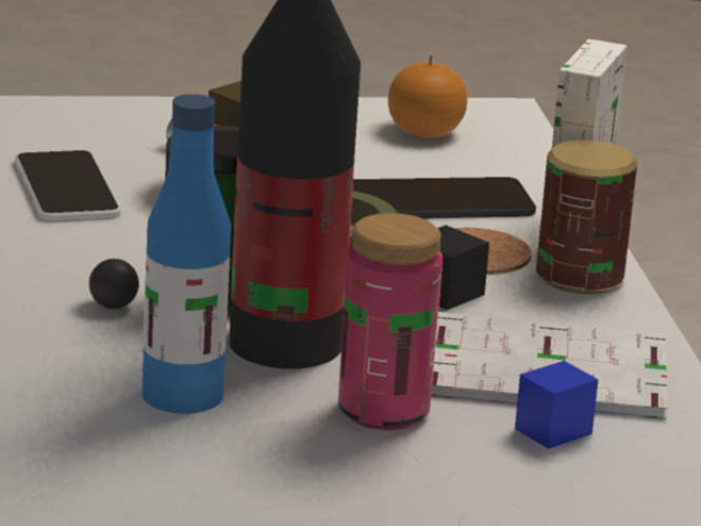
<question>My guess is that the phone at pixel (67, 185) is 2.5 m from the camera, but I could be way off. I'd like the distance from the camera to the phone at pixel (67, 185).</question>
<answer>Approx. 2.3 m.</answer>
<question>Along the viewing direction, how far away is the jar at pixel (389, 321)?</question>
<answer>Approx. 1.8 m.</answer>
